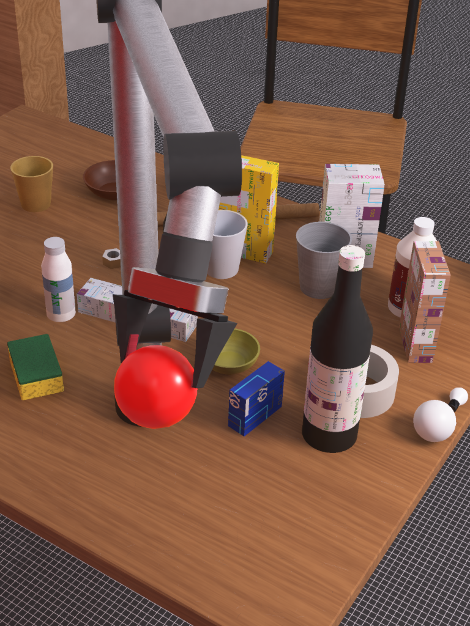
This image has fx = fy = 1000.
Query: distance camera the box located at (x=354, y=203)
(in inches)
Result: ~63 inches
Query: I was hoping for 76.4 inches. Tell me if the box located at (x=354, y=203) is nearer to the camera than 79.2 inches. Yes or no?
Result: Yes
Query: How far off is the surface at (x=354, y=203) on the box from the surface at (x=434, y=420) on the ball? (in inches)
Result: ~16.7 inches
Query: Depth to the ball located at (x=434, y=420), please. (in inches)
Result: ~52.4 inches
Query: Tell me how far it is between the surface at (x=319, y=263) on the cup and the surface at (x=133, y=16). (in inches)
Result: ~24 inches
